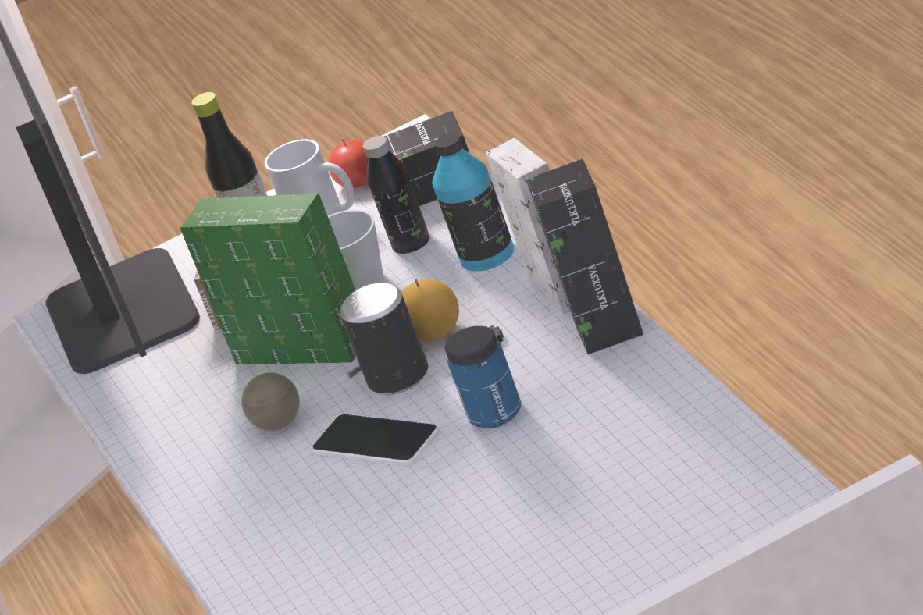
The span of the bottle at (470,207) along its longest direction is 0.17 meters.
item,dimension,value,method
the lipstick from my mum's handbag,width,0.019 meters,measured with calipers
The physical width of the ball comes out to 0.07 meters.
